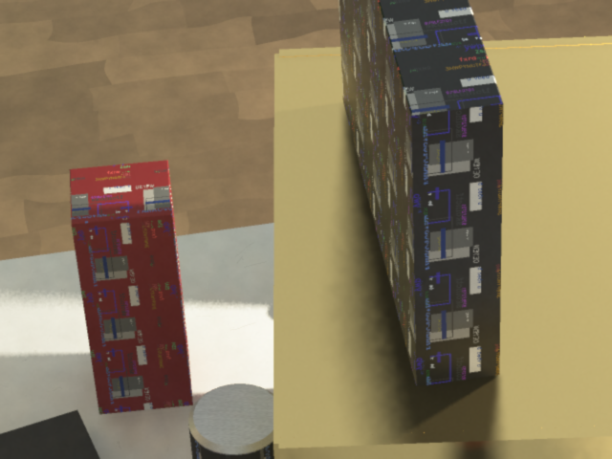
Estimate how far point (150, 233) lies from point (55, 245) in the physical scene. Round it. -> 1.4 meters
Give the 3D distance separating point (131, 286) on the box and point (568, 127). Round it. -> 0.4 meters
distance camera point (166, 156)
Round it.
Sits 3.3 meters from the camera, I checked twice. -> 3.3 meters
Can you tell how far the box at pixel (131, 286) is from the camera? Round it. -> 1.9 meters
